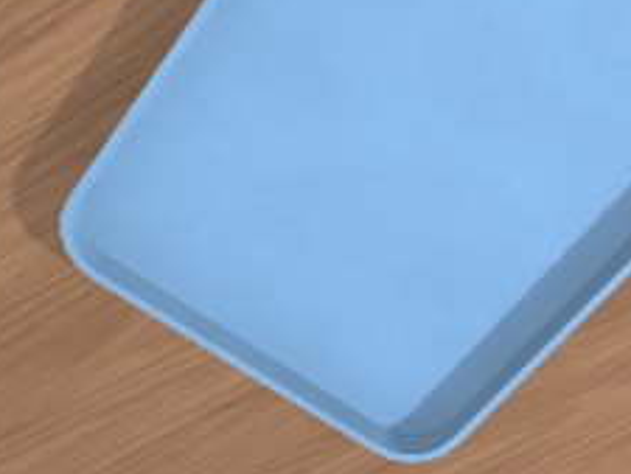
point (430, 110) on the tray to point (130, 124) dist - 0.11 meters
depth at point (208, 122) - 0.415 meters
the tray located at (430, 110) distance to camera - 0.404 meters
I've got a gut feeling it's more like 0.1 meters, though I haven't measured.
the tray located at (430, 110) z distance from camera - 0.404 meters
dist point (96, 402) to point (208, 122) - 0.147 meters
